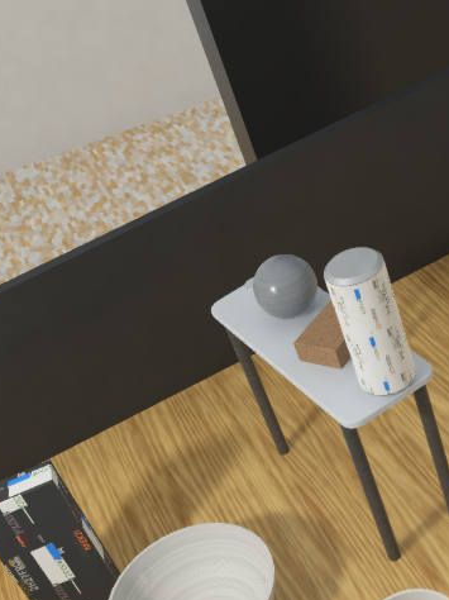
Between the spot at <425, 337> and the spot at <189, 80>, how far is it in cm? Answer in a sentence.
A string stretched from the spot at <189, 80> to the spot at <425, 337> would measure 269.3 centimeters.
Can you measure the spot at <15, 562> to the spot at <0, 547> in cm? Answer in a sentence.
As the crow flies, the spot at <15, 562> to the spot at <0, 547> is 2.7 centimeters.
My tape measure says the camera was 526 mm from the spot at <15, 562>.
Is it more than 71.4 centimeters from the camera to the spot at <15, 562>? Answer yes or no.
No
